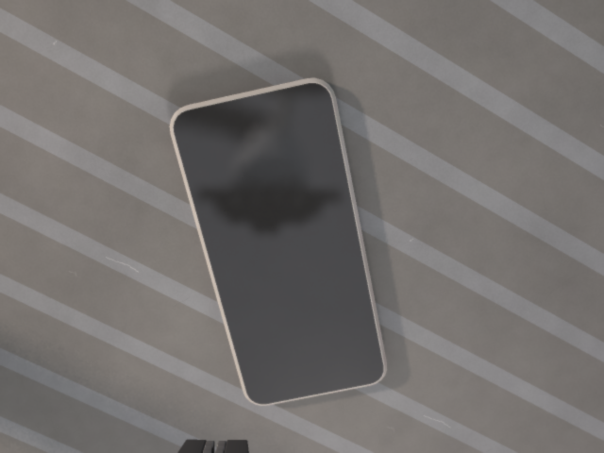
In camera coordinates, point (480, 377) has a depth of 276 mm.
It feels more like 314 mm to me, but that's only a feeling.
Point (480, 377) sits 276 mm from the camera.
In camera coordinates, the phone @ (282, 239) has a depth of 245 mm.
